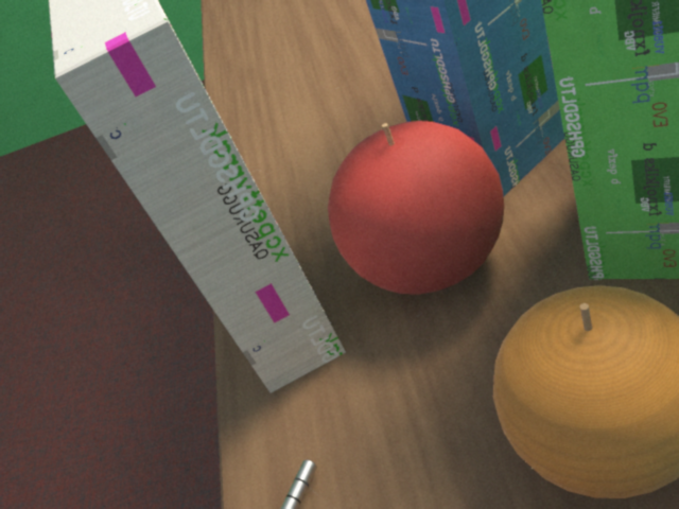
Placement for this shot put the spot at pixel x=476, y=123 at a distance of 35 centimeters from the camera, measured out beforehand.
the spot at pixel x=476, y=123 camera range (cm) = 35
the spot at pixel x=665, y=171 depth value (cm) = 27.2
